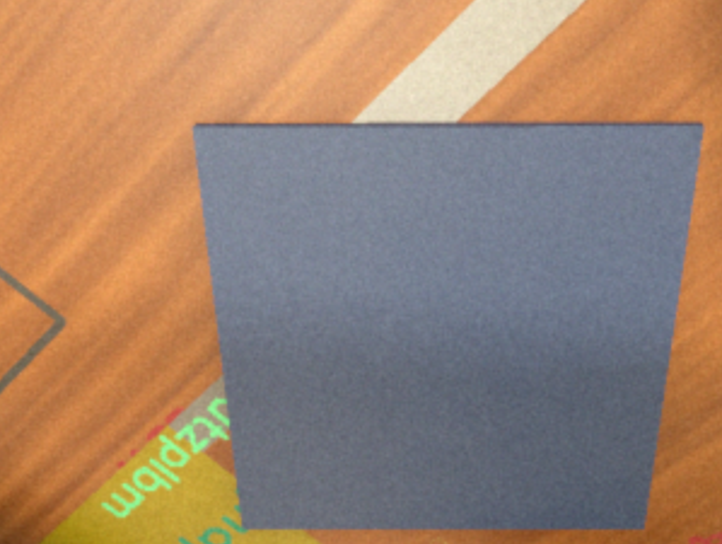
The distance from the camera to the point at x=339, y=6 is 15.7 centimeters.
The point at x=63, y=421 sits 19.3 centimeters from the camera.
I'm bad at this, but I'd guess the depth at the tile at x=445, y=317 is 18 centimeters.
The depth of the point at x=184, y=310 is 18.1 centimeters.
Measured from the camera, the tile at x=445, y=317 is 17.5 centimeters away.
